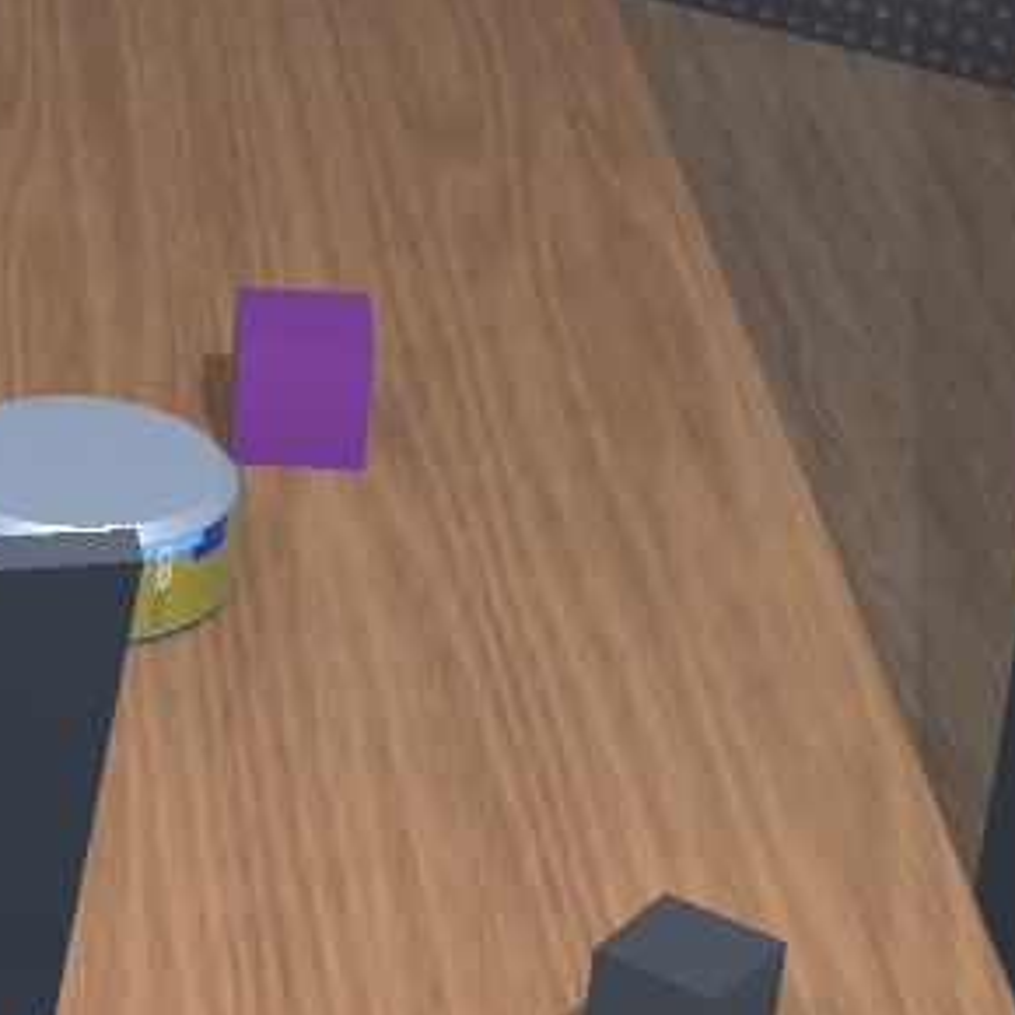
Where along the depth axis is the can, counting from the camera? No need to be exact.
113 cm
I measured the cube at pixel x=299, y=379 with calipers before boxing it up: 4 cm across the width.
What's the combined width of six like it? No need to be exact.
24 cm
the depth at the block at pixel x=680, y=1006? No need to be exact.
100 cm
